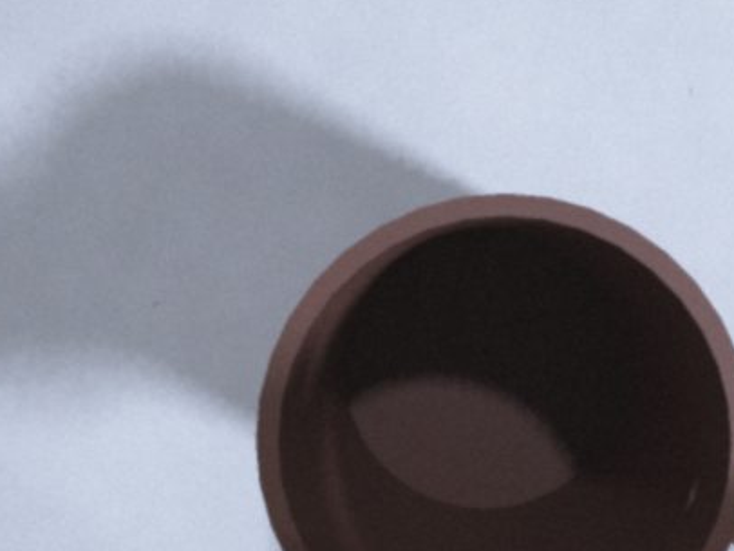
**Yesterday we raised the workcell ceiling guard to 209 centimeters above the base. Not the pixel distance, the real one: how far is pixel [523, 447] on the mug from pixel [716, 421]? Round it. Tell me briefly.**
9 centimeters or so.

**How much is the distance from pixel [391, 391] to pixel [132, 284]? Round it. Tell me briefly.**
Approximately 6 centimeters.

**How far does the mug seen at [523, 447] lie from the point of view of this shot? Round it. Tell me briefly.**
Estimated at 24 centimeters.

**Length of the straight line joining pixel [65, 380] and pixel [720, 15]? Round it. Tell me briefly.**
Around 16 centimeters.

